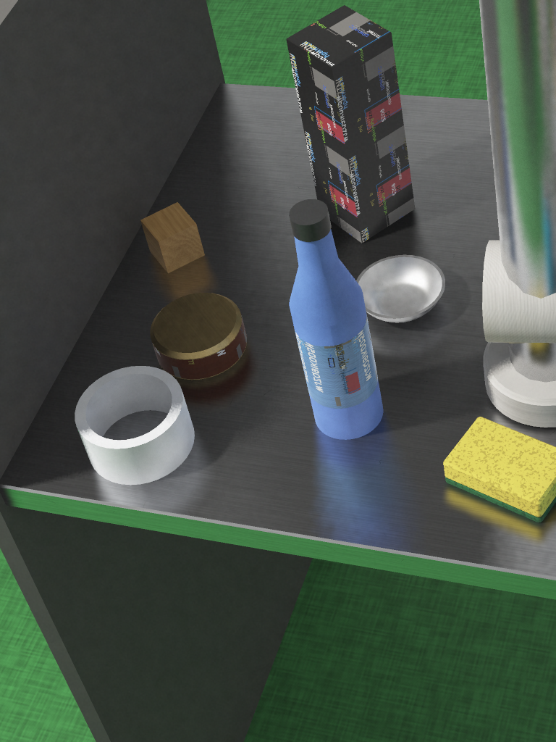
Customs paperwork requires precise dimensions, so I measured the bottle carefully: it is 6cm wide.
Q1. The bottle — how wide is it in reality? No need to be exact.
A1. 6cm.

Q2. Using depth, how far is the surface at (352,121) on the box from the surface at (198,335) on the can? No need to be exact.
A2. Around 24cm.

